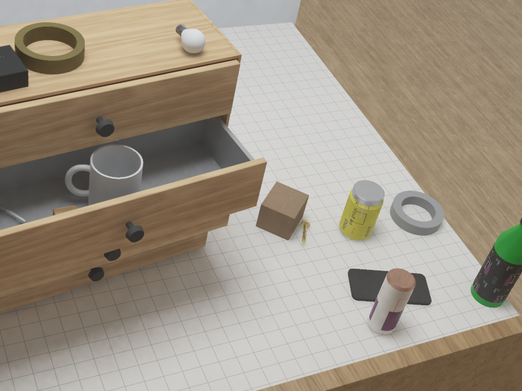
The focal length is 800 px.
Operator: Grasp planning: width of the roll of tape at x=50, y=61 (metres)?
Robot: Around 0.097 meters across.
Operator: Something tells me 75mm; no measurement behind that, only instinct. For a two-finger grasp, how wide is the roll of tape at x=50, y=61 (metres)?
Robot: 0.097 meters, roughly.
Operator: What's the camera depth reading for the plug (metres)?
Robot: Roughly 1.222 meters from the viewpoint.
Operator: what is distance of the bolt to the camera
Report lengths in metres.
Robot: It's 1.64 meters away.
